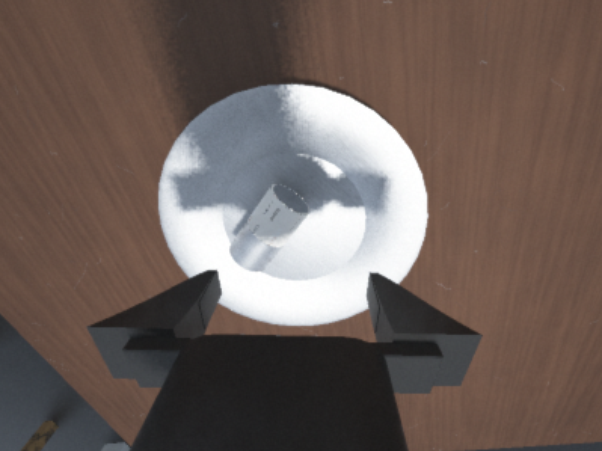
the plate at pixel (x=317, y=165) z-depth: 196 millimeters
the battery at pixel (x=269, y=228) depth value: 185 millimeters
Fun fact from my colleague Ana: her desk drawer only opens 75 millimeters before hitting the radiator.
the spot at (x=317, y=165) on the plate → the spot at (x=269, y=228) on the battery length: 57 millimeters
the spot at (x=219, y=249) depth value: 231 millimeters
